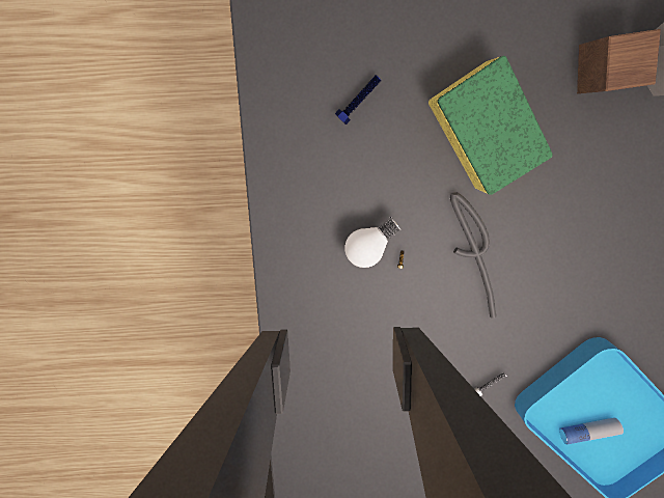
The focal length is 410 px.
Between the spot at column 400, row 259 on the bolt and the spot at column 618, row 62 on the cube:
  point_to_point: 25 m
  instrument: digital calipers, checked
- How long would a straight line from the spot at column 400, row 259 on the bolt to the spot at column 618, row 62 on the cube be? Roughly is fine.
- 25 m can't be right. It looks like about 25 cm.
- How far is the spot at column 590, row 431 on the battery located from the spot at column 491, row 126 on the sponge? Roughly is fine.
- about 38 cm
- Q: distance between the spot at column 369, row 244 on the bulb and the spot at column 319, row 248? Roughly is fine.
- about 6 cm
